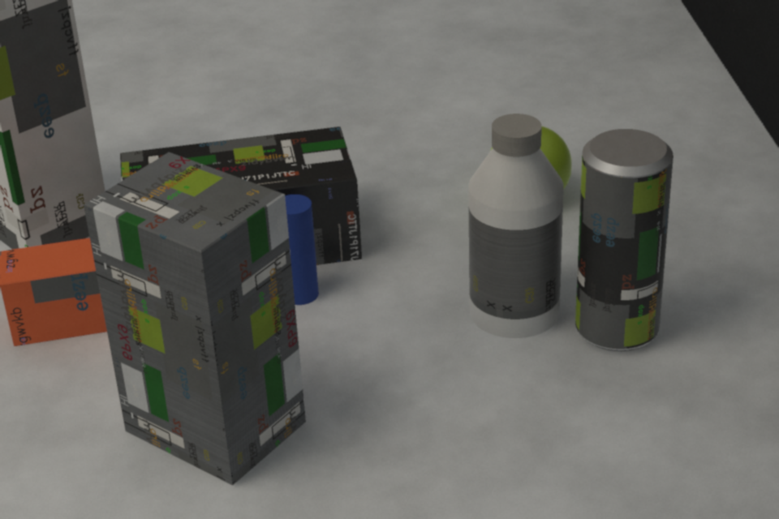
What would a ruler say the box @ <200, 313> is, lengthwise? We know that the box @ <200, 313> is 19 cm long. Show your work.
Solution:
Actual size ≈ 19.0 cm (from the question)
So the length is 19.0 cm.
